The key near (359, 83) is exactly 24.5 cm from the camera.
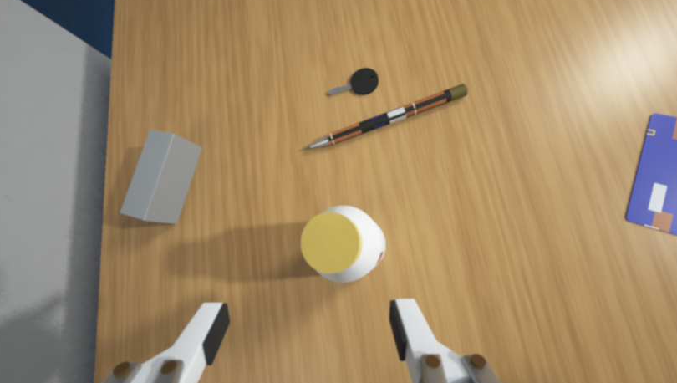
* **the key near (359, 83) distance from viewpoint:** 24.5 cm
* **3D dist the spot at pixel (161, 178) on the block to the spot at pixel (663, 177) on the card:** 36.5 cm
